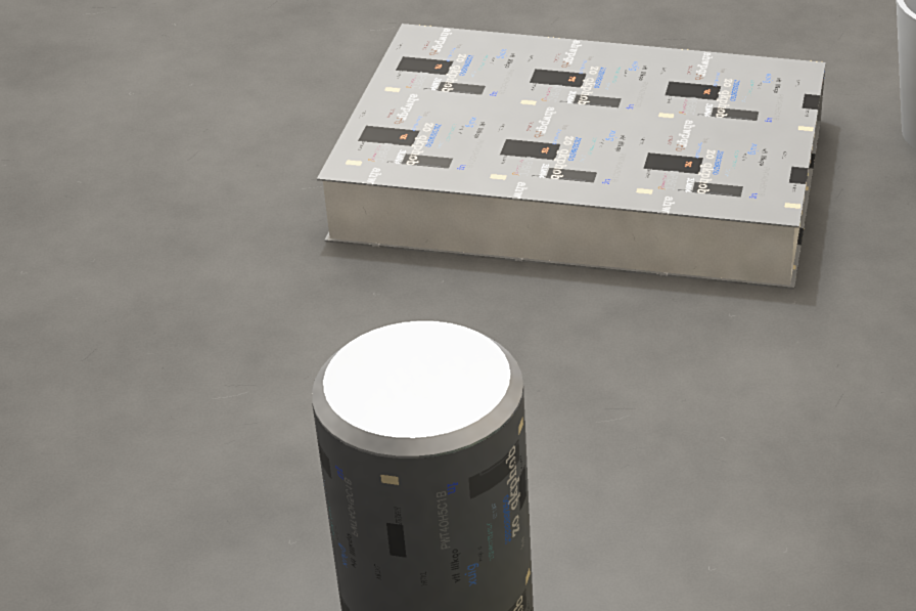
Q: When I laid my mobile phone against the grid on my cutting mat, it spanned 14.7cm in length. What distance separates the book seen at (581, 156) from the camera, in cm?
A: 83.3cm.
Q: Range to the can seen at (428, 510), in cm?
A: 55.9cm.
